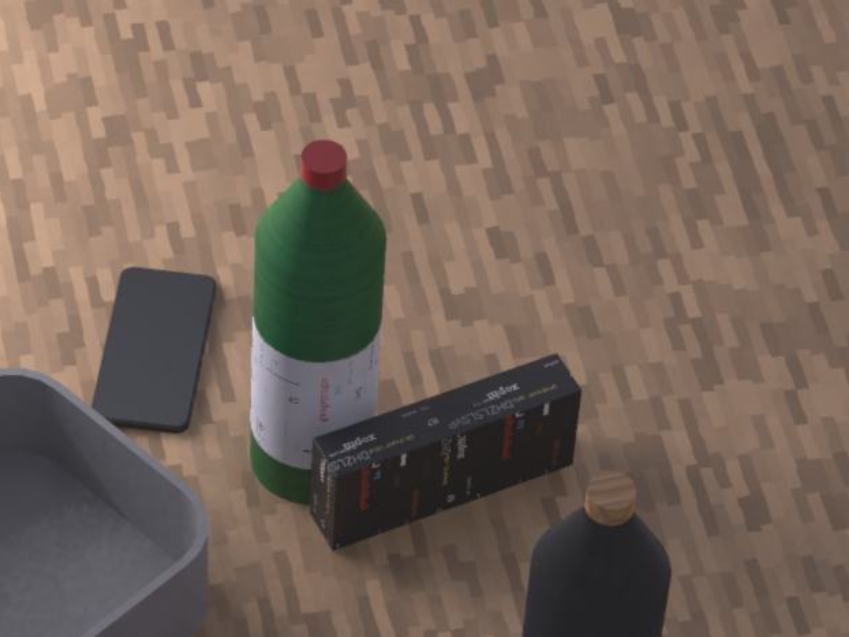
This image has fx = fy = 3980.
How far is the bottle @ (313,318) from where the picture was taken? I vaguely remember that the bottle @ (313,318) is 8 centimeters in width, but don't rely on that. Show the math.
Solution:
Real span ~ 8.7 cm
Edge pixels: (252, 320), (381, 323)
Span in the image = sqrt((381 - 252)**2 + (323 - 320)**2) = 129 px
Depth = focal length * real span / span in the image = 3980 * 8.7 / 129 = 268.4 cm
